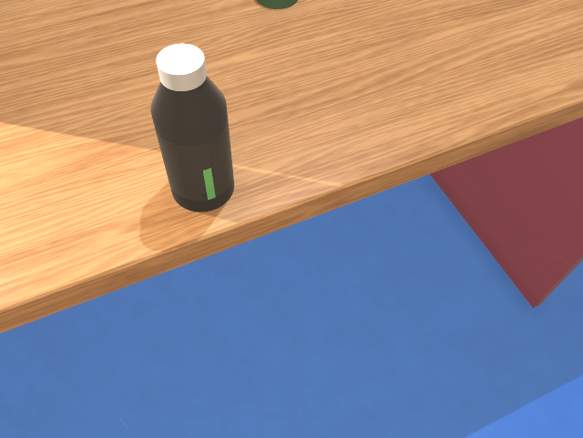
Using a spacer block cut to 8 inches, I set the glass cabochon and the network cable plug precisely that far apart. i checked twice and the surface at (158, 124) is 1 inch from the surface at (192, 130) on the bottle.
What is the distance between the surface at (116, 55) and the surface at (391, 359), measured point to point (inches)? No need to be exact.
Approx. 32 inches.
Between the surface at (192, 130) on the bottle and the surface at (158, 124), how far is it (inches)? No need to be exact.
1 inch.
